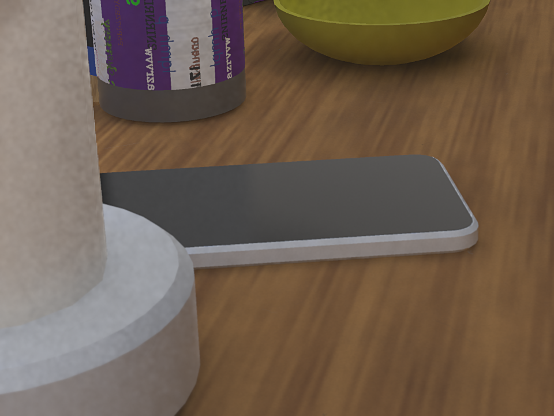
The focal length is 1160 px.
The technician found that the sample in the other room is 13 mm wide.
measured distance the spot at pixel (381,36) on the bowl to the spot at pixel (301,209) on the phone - 175 mm
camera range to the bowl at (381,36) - 557 mm
